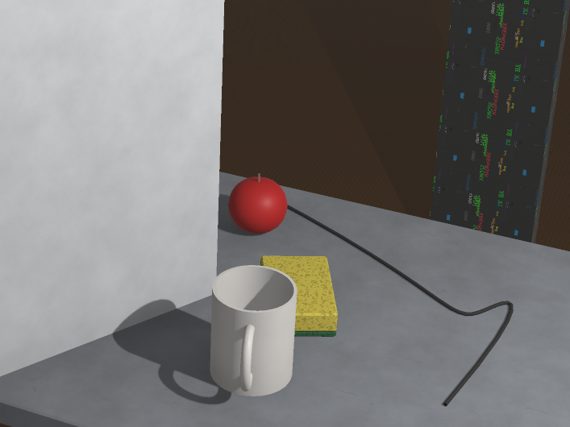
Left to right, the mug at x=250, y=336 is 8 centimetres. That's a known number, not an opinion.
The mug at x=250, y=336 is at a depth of 138 centimetres.
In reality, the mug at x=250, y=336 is 8 centimetres wide.
